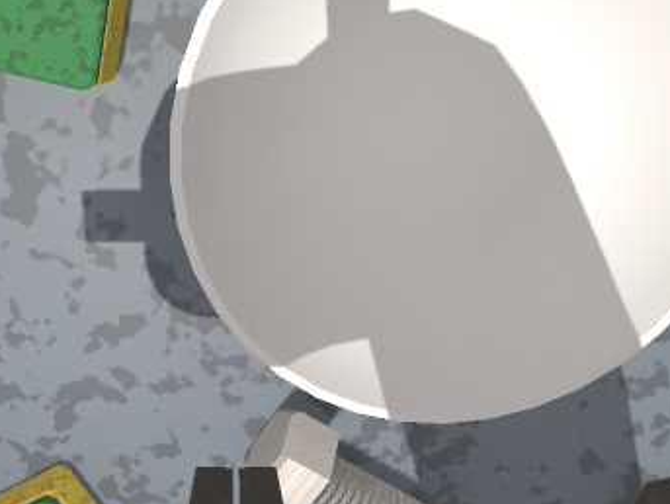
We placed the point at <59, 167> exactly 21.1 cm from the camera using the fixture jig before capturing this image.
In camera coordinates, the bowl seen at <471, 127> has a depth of 22 cm.
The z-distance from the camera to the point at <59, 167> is 21.1 cm.
